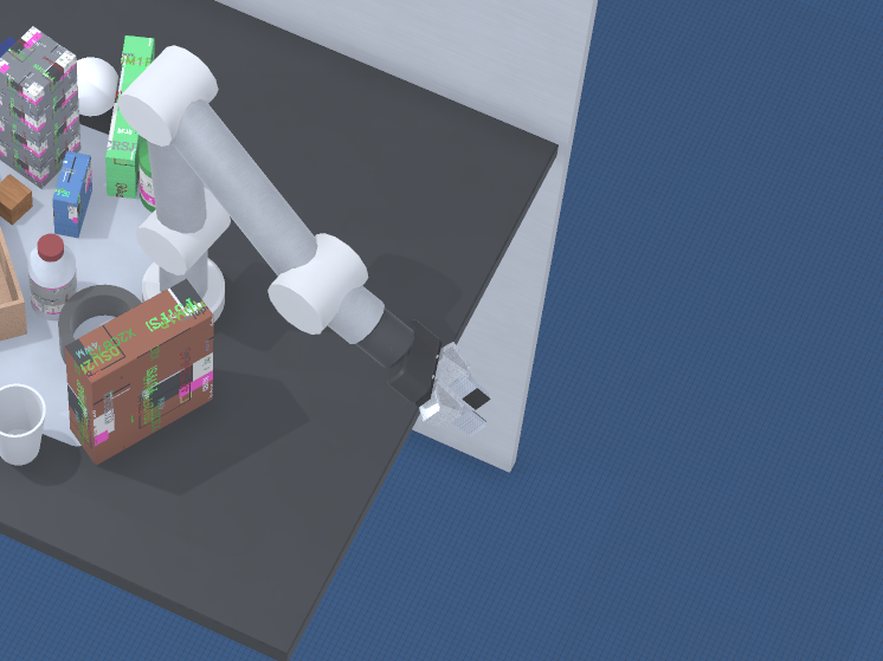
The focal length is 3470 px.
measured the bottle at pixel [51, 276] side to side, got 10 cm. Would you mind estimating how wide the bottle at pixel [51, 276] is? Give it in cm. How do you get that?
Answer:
Real span = 10.0 cm (your figure)
No estimate is needed, so the answer is 10.0 cm.
